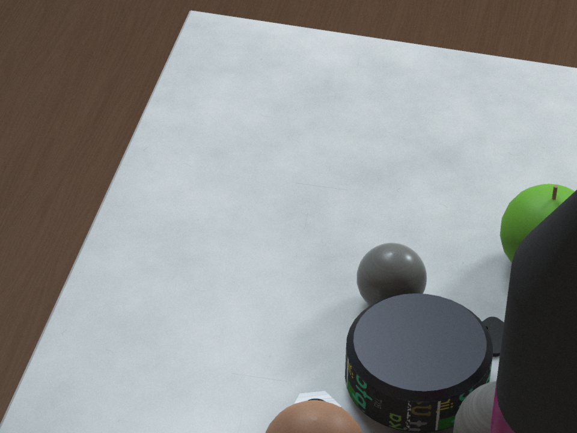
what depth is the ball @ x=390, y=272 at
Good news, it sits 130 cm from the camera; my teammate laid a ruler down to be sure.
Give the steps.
Distance = 130.0 cm, as given
No estimate is needed, so the answer is 130.0 cm.
